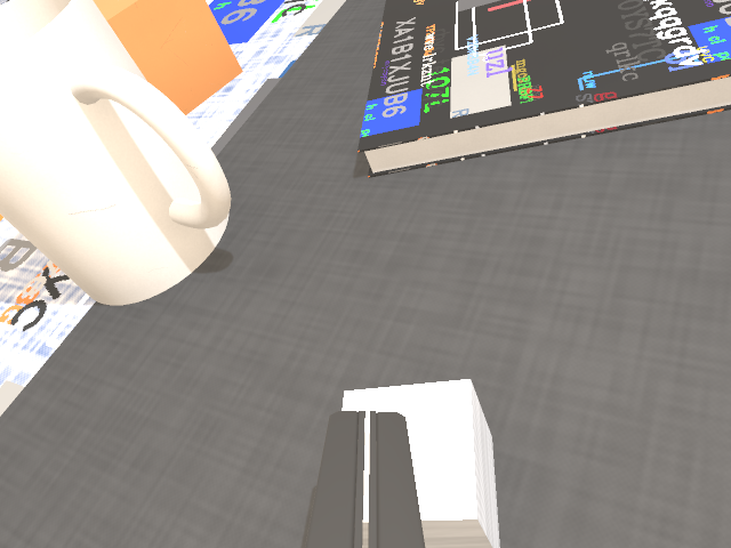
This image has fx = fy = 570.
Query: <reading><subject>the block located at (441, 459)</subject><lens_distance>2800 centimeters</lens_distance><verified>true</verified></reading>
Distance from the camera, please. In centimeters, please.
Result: That 2800 centimeters doesn't fit this picture. I'd estimate 11.4 centimeters.
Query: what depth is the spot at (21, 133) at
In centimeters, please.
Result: 17.1 centimeters
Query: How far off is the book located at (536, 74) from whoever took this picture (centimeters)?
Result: 21.5 centimeters
